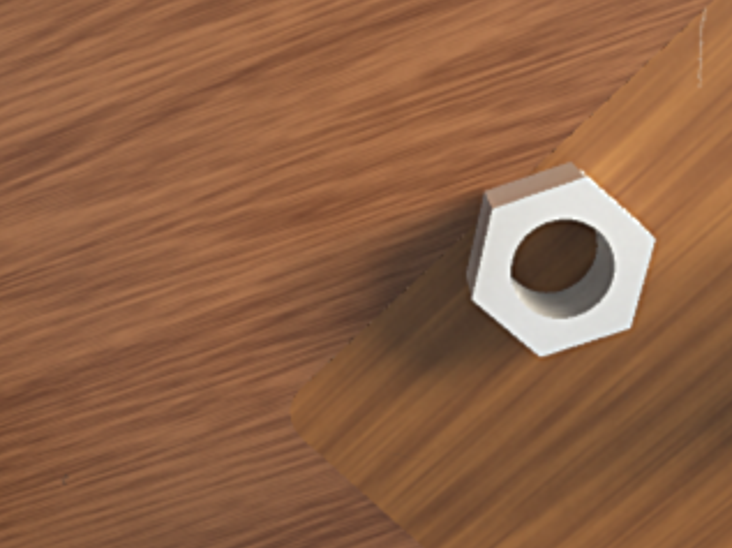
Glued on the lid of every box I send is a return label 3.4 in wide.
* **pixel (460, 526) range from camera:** 11 in
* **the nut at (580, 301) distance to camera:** 9 in
